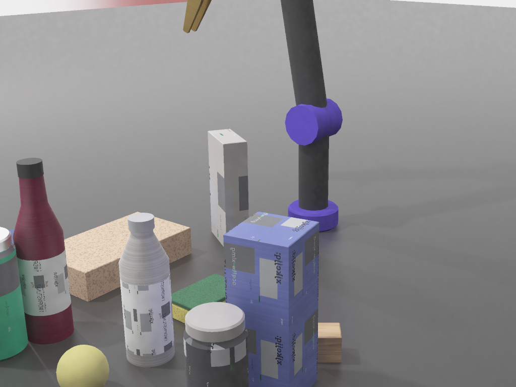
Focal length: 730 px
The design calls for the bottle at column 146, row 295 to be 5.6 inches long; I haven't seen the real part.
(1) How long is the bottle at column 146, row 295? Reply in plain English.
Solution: The true length of the bottle at column 146, row 295, not its pixel size, is 7.3 inches.
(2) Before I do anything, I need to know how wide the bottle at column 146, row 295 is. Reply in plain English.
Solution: The physical width of the bottle at column 146, row 295 comes out to 2.2 inches.
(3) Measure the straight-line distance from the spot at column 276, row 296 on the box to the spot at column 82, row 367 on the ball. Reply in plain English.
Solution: Going straight from the spot at column 276, row 296 on the box to the spot at column 82, row 367 on the ball covers 9 inches.
